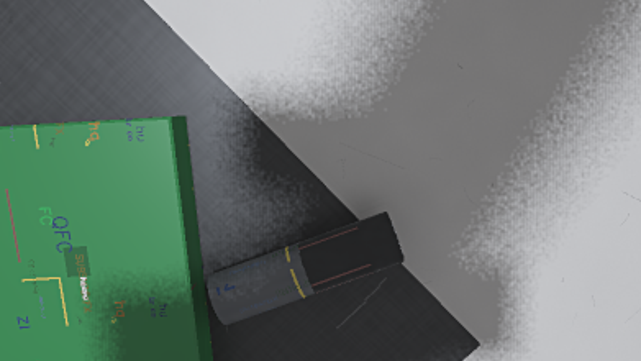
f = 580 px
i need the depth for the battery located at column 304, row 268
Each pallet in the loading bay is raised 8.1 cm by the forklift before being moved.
18.7 cm

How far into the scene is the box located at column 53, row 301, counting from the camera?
18.5 cm

